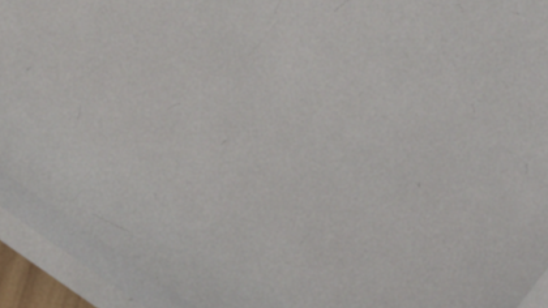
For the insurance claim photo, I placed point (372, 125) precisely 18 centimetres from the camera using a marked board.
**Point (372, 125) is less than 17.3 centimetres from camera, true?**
No.

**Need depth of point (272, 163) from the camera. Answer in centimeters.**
18.5 centimetres.

